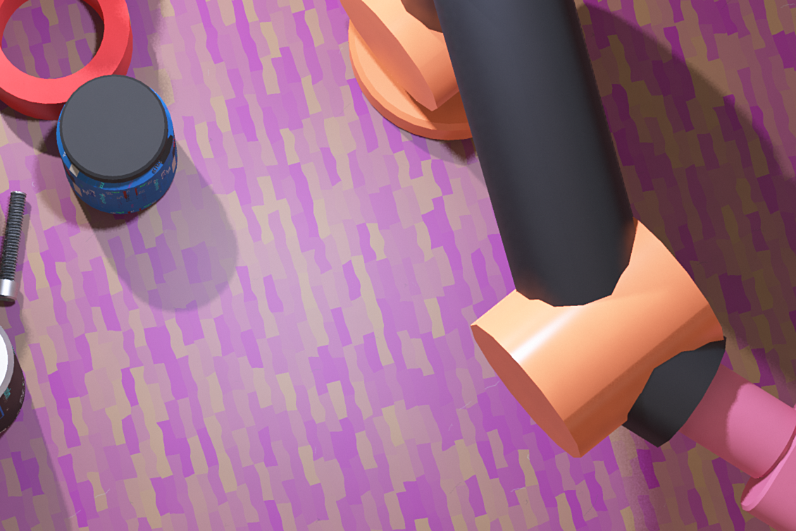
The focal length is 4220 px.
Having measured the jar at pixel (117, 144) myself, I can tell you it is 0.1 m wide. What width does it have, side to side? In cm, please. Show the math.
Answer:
True size = 10.0 cm (your figure)
No estimate is needed, so the answer is 10.0 cm.
